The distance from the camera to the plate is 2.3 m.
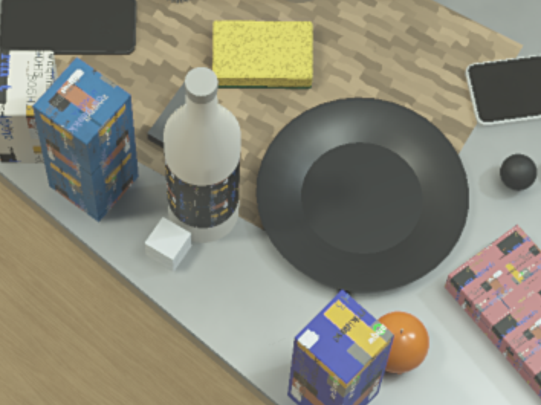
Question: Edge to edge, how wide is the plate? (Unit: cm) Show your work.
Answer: Distance from the camera = 230.0 cm (as stated)
Edge pixels: (257, 194), (468, 194)
Span in pixels = 468 - 257 = 211 px
Focal length ≈ 1790 px
Physical span = distance from the camera × span in pixels / focal length = 230.0 × 211 / 1790 = 27.1 cm
